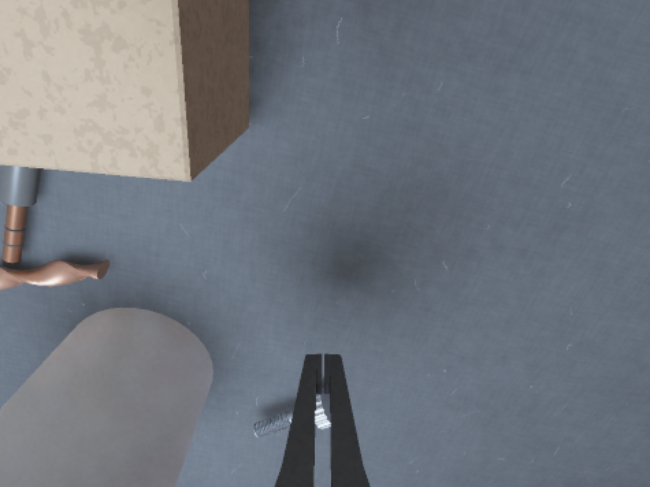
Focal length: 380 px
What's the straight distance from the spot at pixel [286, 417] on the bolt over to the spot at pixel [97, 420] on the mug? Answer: 9.4 centimeters
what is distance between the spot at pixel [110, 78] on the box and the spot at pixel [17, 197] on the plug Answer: 10.5 centimeters
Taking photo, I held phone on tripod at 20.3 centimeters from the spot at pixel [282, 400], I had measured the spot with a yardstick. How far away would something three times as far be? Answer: 60.9 centimeters
